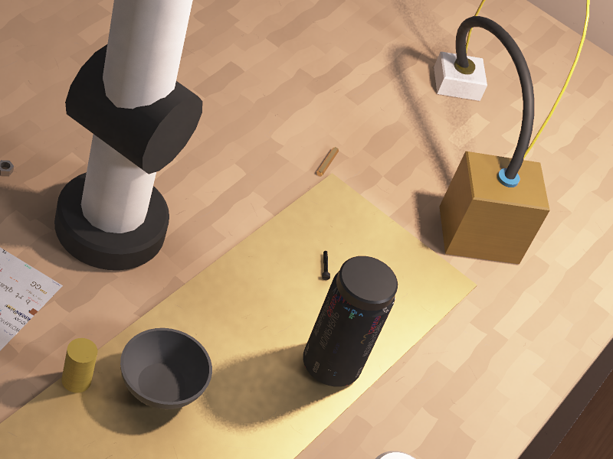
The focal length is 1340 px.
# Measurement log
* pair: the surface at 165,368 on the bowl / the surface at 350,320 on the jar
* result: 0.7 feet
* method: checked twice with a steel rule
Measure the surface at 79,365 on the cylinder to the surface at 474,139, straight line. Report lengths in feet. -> The distance from the surface at 79,365 on the cylinder to the surface at 474,139 is 2.3 feet.
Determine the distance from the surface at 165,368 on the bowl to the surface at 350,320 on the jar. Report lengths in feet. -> Straight-line distance, the surface at 165,368 on the bowl to the surface at 350,320 on the jar: 0.7 feet.
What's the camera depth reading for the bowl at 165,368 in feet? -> The distance from the camera to the bowl at 165,368 is 4.8 feet.
